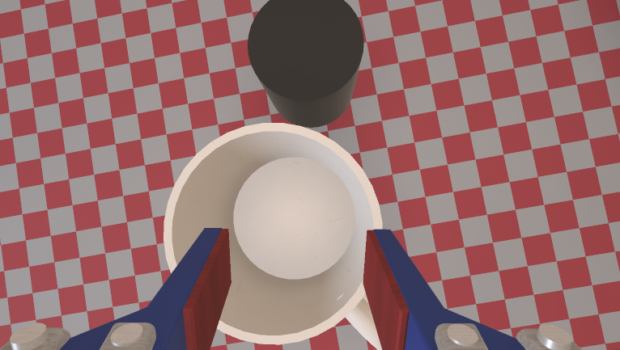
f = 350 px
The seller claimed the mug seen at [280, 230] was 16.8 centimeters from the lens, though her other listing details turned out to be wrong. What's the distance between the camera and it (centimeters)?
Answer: 20.4 centimeters
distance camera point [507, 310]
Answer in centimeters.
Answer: 19.9 centimeters
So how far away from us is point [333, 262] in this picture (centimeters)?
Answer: 20.1 centimeters
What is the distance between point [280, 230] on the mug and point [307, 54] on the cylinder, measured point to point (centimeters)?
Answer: 9.9 centimeters
